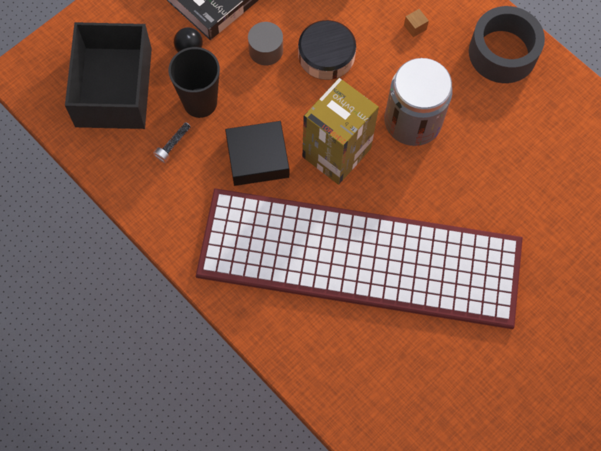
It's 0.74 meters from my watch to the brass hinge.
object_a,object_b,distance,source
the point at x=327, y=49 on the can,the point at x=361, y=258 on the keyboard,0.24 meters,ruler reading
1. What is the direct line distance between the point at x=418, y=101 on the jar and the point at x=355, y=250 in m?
0.16 meters
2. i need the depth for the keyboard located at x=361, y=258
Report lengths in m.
1 meter
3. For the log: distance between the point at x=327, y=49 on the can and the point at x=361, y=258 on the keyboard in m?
0.24 meters
